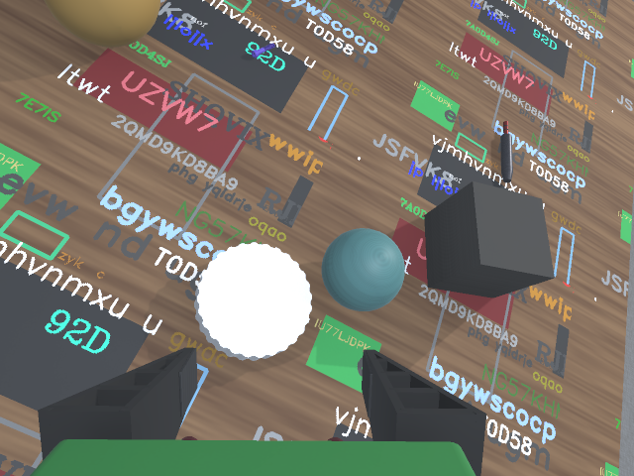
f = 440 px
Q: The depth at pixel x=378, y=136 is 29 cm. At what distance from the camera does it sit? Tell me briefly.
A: 29 cm from the camera.
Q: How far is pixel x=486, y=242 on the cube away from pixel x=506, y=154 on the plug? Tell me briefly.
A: Straight line: 11.9 cm.
